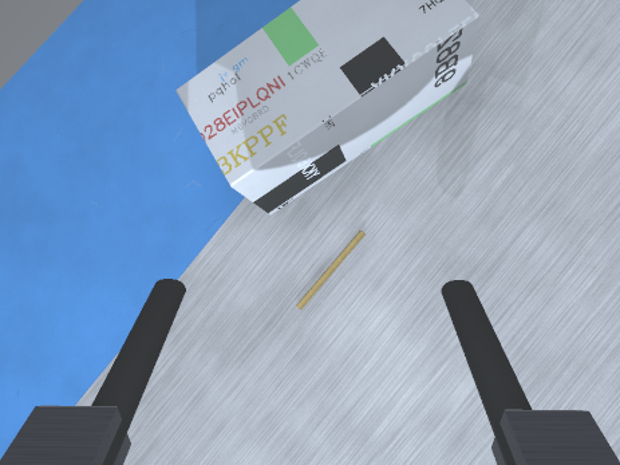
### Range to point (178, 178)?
It's about 9.6 inches away.

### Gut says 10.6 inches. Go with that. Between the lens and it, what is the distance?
I'd estimate 9.6 inches.

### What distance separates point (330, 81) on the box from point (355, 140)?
My estimate is 1.4 inches.

